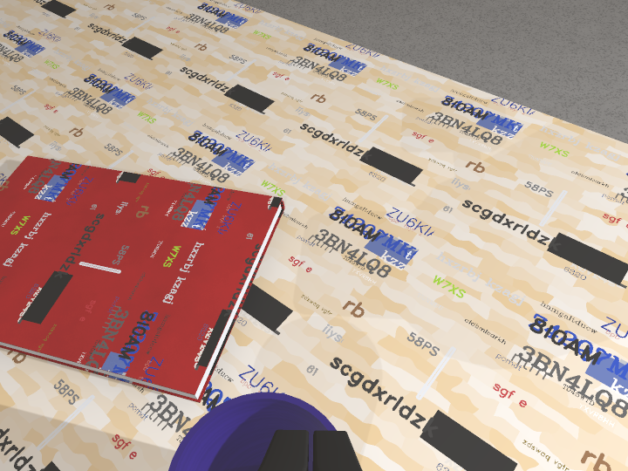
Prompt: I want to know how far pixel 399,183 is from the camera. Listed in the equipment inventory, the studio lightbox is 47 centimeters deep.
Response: roughly 45.7 centimeters

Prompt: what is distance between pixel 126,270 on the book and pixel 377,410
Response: roughly 20.9 centimeters

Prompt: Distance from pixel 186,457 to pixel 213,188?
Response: roughly 26 centimeters

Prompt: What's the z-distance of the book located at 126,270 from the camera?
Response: roughly 41 centimeters

